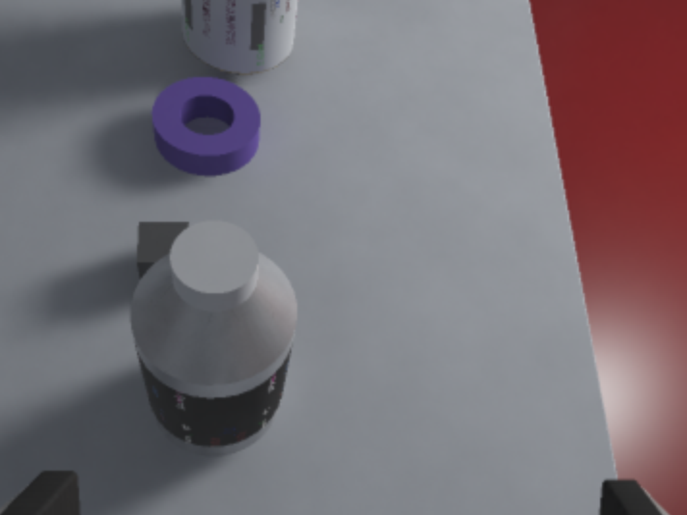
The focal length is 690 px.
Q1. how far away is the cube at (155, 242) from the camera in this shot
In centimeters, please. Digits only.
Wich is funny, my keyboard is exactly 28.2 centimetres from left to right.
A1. 36.5

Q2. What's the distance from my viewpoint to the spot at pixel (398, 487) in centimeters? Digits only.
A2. 33.9

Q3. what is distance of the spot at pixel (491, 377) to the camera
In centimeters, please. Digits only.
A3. 37.9

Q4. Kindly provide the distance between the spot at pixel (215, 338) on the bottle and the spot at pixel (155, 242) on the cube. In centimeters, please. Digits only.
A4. 12.8

